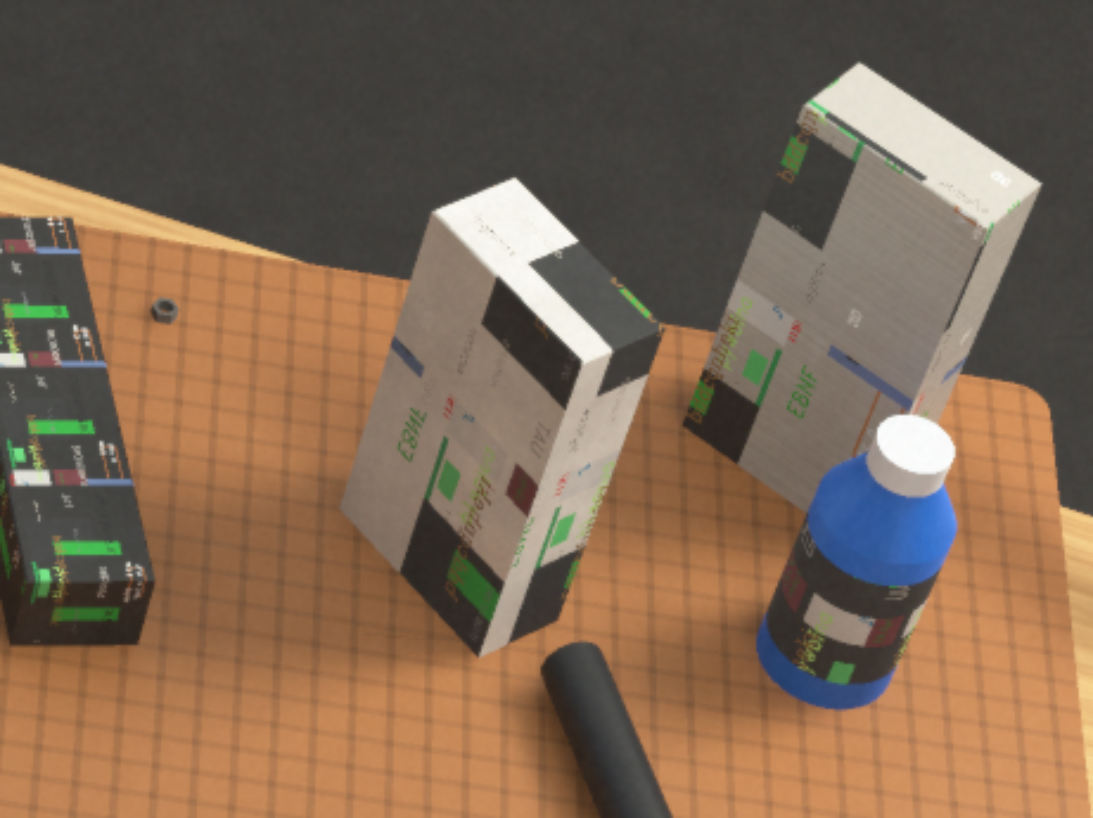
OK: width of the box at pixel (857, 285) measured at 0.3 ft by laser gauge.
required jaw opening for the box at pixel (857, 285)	0.3 ft
